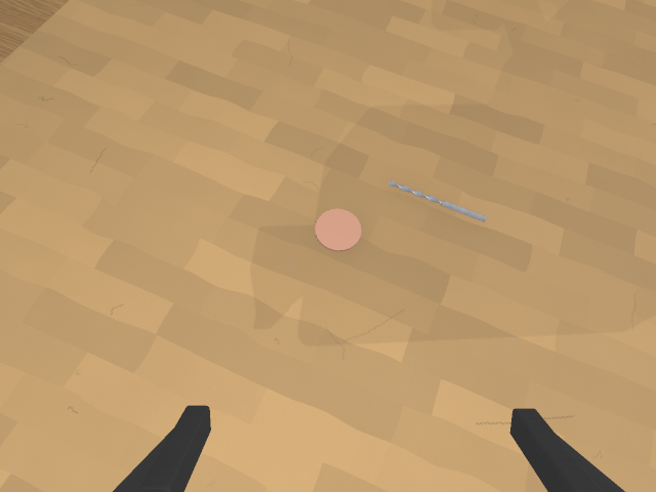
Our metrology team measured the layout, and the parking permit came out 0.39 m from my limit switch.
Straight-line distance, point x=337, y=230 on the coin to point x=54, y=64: 0.2 m.
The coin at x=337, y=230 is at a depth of 0.21 m.
